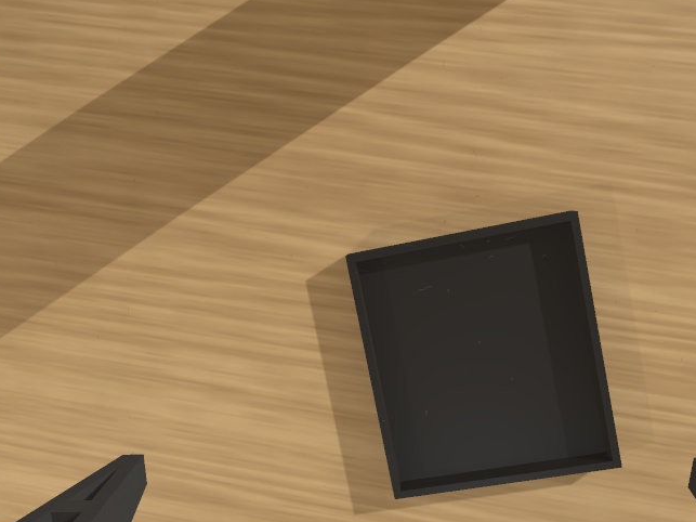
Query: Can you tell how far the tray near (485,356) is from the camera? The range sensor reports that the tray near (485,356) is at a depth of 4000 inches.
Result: About 15.2 inches, going by the photo. Is 4000 inches a typo?
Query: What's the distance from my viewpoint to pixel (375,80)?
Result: Somewhere near 14.8 inches.
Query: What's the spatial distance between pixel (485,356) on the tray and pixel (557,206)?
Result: That's roughly 4.5 inches.
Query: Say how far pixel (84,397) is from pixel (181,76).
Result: roughly 9.9 inches
